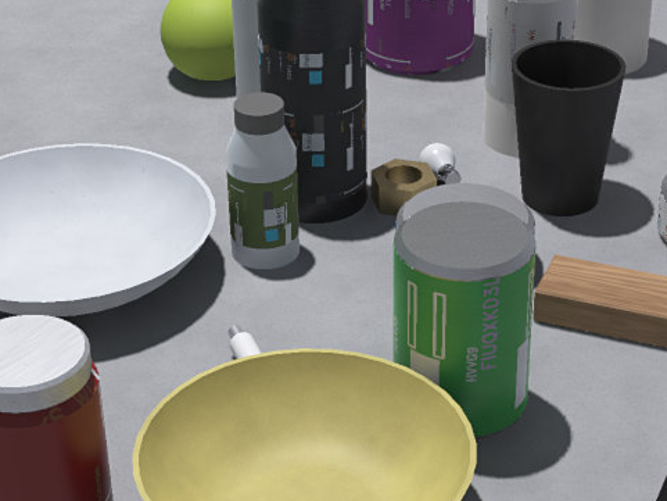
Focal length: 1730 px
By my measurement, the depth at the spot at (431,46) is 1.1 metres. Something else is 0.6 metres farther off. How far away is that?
Going by the figure you gave, it's 1.7 metres.
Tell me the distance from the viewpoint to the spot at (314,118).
0.929 metres from the camera.
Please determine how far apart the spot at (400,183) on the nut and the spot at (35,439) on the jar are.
Straight line: 0.353 metres.
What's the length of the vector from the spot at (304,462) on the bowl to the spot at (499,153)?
Straight line: 0.31 metres.
